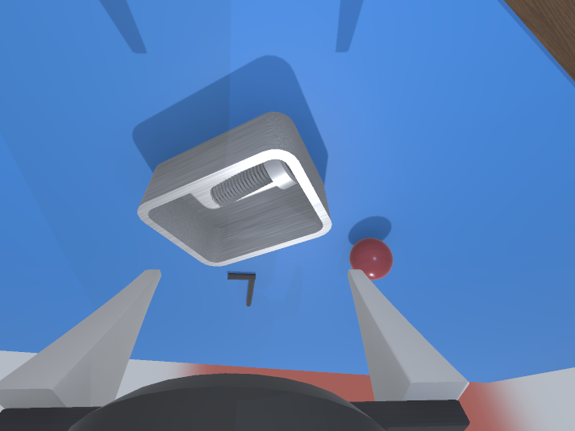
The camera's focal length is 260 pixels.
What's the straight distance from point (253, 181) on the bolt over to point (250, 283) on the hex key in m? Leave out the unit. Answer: 0.177
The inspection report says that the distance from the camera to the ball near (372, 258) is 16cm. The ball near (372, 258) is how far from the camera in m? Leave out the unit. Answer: 0.16
